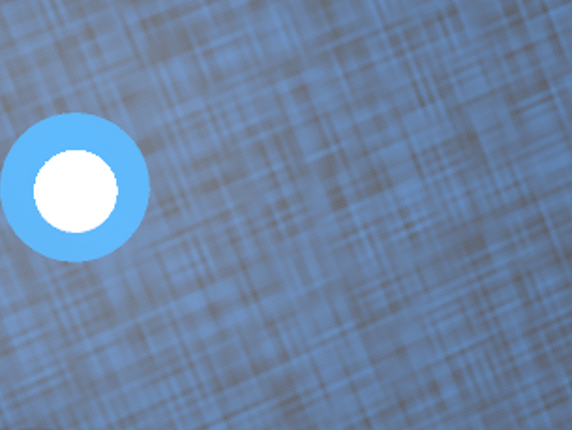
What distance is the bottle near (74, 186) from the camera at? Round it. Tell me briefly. Estimated at 31 centimetres.
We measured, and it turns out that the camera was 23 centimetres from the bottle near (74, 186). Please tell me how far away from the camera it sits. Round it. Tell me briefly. The depth is 23 centimetres.
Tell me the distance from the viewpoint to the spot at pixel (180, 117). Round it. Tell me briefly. Depth: 33 centimetres.
